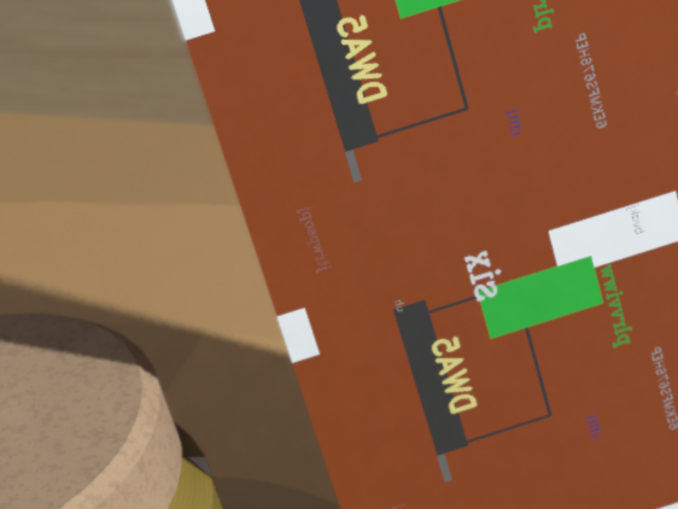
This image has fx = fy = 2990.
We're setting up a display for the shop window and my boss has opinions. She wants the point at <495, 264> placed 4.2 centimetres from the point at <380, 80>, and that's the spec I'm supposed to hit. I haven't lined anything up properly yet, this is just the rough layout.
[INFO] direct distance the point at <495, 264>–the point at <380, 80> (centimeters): 3.4
